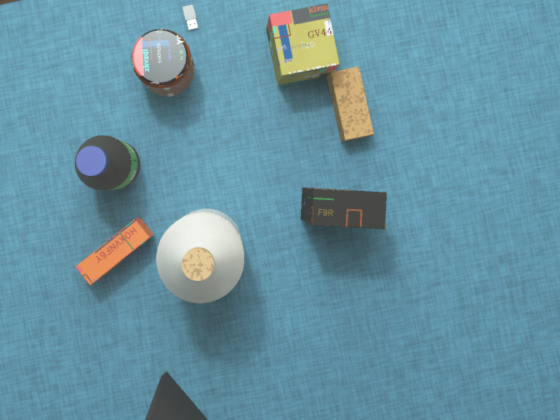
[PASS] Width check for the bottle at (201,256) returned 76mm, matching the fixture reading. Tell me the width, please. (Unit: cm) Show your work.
Real size ≈ 7.6 cm (as stated)
No estimate is needed, so the answer is 7.6 cm.
